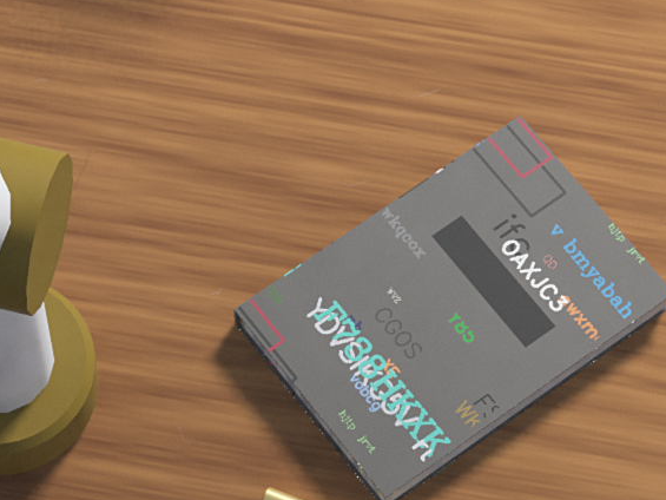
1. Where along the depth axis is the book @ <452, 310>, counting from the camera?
1.47 m
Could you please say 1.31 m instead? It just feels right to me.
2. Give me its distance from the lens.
1.47 m
